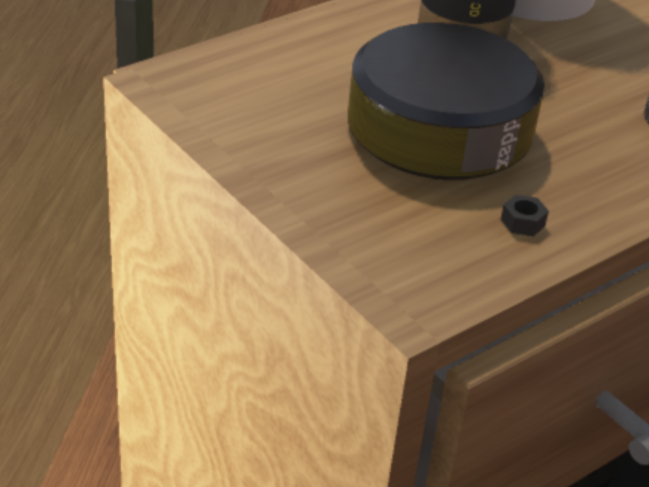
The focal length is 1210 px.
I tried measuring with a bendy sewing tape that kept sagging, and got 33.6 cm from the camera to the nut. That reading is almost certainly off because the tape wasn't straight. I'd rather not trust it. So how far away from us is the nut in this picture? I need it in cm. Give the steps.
Actual size ≈ 1.8 cm
Endpoints: (501, 211), (547, 219)
Size in pixels = √((547 - 501)² + (219 - 211)²) = 47 px
Distance = focal length · actual size / size in pixels = 1210 · 1.8 / 47 = 46.3 cm
